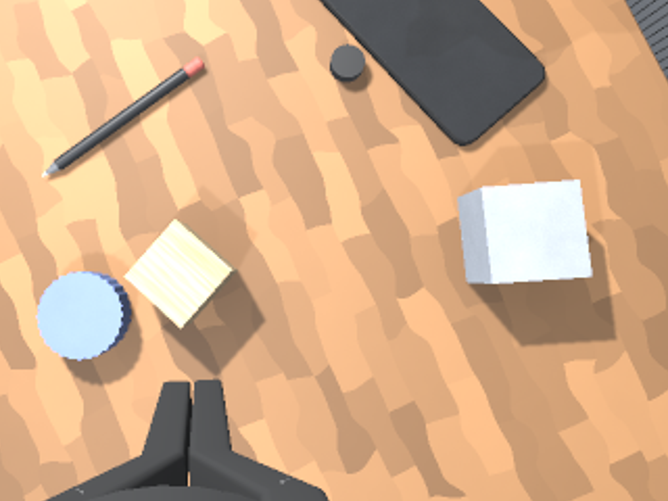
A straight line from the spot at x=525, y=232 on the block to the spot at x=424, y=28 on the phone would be 14.4 centimeters long.
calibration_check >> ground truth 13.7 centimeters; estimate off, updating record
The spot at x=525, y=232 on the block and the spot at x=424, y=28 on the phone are 13.7 centimeters apart.
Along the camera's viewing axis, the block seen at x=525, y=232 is 36.4 centimeters out.
